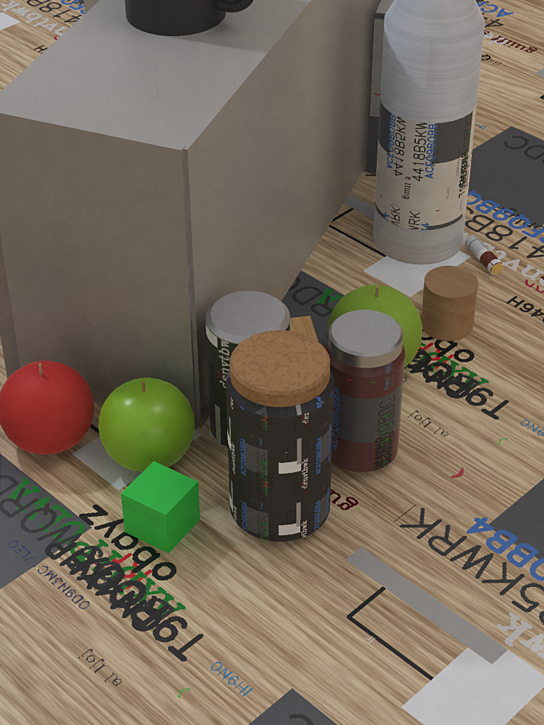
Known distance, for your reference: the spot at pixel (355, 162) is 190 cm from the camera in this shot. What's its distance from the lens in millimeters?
1900
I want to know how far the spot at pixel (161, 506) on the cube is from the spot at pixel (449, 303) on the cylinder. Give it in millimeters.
451
